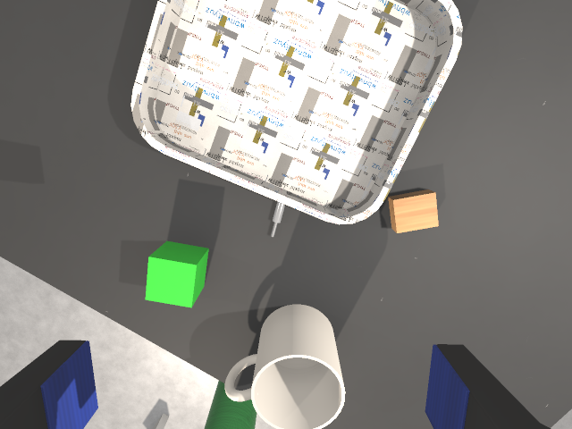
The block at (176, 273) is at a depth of 32.8 cm.
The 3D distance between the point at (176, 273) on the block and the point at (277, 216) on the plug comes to 11.8 cm.
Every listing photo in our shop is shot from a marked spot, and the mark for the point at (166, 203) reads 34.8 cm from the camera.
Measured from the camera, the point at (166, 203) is 34.8 cm away.
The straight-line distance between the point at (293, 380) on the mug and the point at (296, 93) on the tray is 31 cm.
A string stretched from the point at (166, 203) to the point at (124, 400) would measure 158.1 cm.
